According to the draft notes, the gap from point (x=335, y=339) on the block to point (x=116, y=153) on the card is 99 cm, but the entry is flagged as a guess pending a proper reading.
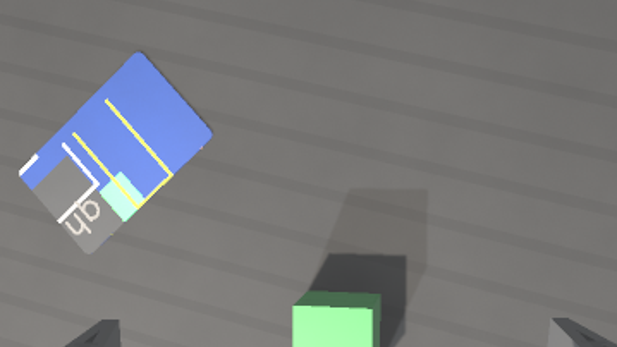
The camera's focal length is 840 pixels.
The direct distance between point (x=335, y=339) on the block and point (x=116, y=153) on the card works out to 14 cm.
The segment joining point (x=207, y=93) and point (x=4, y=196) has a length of 11 cm.
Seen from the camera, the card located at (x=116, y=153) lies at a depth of 39 cm.
